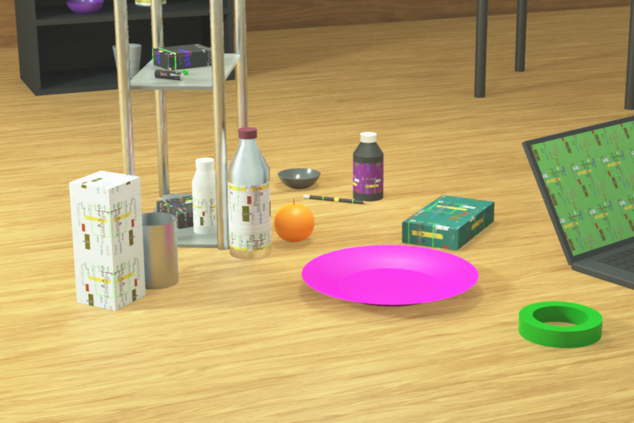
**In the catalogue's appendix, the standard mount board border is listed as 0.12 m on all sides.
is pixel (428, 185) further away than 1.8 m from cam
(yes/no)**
yes

